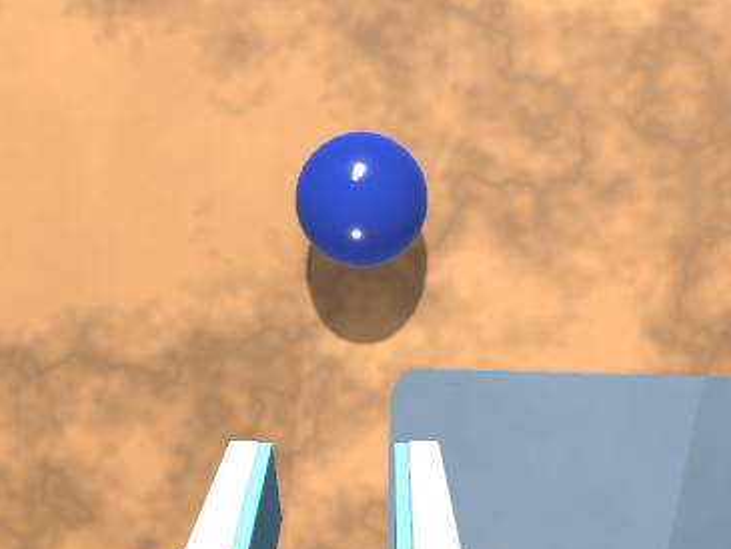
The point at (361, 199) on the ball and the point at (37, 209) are 13.6cm apart.
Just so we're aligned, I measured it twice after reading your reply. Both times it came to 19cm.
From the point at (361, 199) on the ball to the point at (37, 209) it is 19cm.
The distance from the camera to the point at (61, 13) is 34.9cm.
